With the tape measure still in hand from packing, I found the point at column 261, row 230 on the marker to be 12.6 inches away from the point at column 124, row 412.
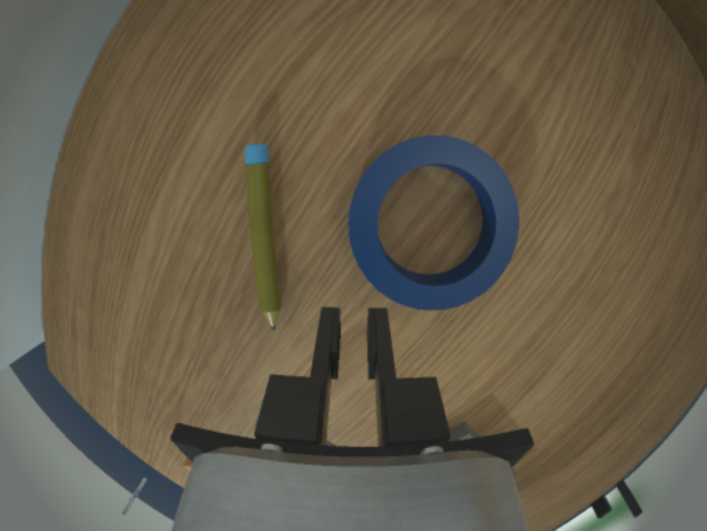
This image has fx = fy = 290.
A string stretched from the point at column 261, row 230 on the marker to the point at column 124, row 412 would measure 12.6 inches.
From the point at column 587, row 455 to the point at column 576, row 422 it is 4.5 inches.
